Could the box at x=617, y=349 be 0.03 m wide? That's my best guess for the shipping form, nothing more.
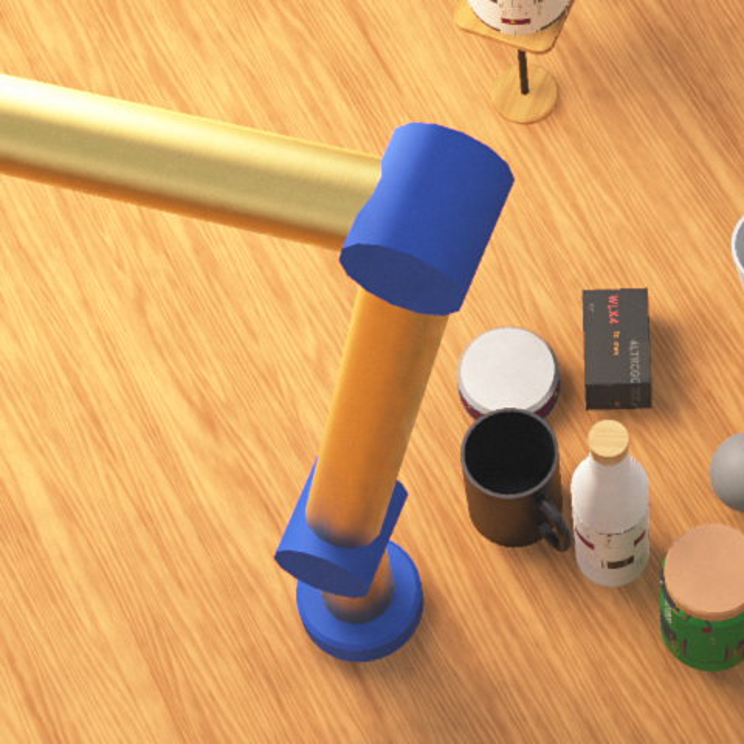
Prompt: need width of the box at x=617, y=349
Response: 0.05 m

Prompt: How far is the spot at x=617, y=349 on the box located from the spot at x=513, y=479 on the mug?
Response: 0.14 m

